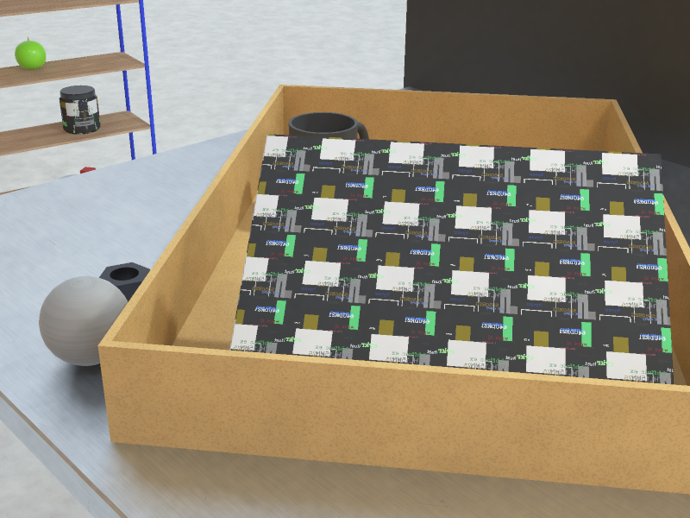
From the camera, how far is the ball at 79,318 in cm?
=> 63.8 centimeters.
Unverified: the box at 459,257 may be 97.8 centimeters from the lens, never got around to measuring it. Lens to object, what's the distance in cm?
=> 62.1 centimeters.
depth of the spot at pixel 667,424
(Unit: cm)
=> 53.6 centimeters.
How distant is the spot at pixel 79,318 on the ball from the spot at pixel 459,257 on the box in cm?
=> 27.1 centimeters.
